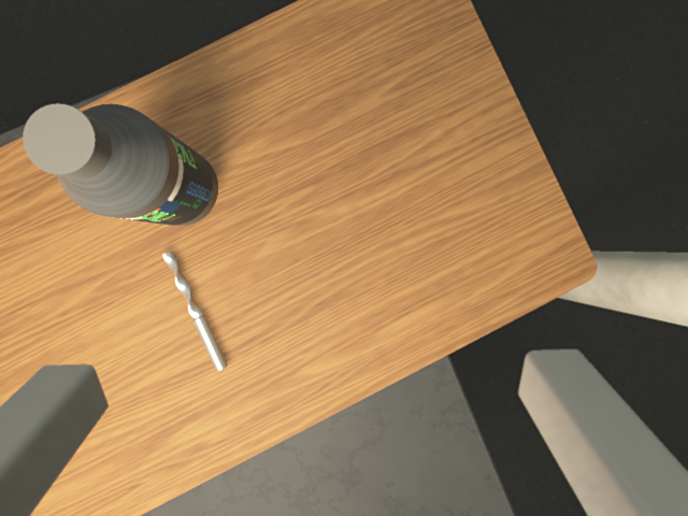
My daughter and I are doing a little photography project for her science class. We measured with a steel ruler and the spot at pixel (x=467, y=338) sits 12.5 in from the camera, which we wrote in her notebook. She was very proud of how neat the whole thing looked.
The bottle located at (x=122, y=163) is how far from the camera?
Around 7.5 in.
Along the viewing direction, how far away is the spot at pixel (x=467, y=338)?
12.5 in.
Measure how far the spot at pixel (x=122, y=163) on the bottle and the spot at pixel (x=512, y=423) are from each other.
Around 51.3 in.
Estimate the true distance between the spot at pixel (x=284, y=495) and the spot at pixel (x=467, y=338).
Around 7.8 in.
